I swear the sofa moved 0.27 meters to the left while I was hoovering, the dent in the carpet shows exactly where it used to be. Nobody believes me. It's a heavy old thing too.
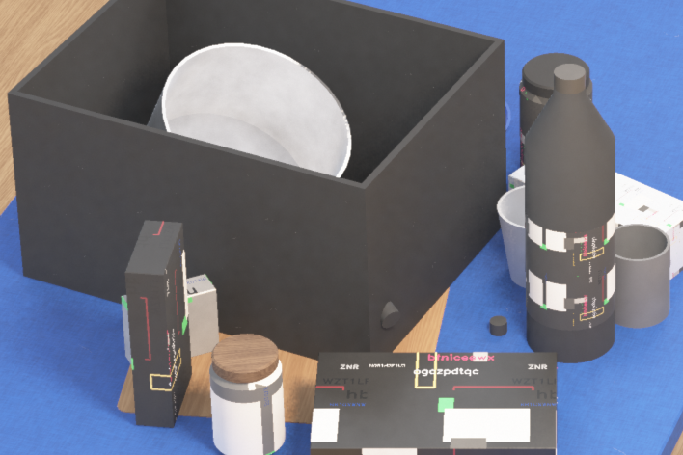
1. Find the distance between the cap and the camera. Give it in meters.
Roughly 4.17 meters from the viewpoint.
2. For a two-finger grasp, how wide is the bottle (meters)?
Around 0.09 meters, I'd say.
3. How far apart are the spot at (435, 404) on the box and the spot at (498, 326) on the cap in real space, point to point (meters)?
It comes to 0.21 meters.
